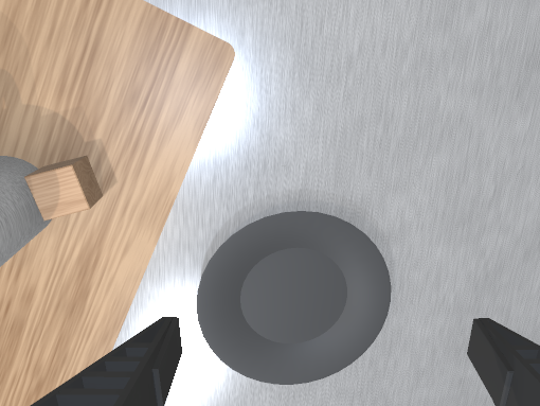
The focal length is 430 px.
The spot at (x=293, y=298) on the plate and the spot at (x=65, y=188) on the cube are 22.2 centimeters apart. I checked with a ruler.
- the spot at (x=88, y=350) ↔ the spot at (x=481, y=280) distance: 39.4 centimeters
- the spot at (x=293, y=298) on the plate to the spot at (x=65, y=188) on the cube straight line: 22.2 centimeters
